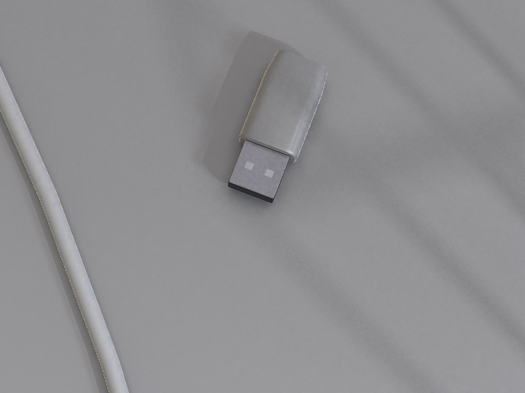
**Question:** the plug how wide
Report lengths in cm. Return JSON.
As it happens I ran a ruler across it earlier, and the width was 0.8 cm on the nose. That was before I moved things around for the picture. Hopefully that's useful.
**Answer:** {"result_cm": 0.8}

